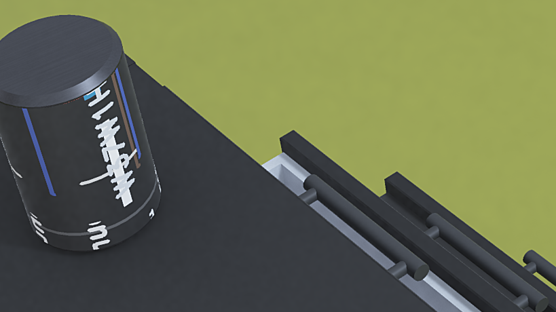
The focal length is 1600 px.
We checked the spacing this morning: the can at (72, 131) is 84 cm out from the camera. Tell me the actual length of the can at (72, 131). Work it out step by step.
Distance ≈ 84.0 cm, as given
Endpoints: (37, 20), (112, 246)
Span in pixels = √((112 − 37)² + (246 − 20)²) = 238 px
Real span = distance × span in pixels ÷ focal length = 84.0 × 238 ÷ 1600 = 12.5 cm
